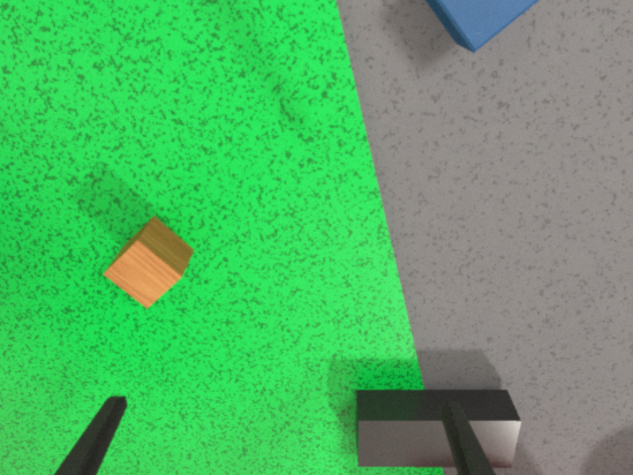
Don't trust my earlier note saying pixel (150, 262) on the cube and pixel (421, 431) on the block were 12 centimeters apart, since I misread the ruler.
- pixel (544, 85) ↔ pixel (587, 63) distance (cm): 1.5
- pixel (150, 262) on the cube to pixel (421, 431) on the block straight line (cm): 14
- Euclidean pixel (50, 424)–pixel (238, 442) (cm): 9.7
